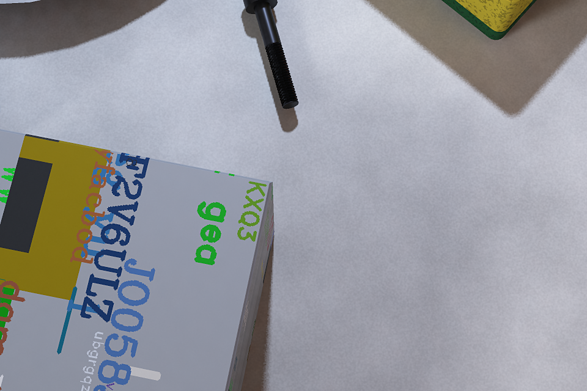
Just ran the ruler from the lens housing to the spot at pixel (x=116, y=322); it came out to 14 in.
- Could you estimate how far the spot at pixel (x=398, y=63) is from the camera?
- It's 18 in away.
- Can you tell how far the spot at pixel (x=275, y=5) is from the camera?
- That's 18 in.
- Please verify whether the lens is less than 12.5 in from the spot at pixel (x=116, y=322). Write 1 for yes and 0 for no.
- 0
